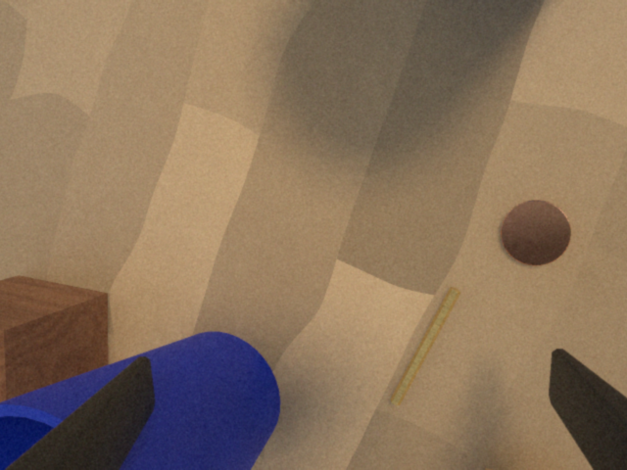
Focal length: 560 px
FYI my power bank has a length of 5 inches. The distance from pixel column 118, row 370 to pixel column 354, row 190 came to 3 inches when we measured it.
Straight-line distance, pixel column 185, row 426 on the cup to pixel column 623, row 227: 4 inches.
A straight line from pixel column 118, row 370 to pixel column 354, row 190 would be 3 inches long.
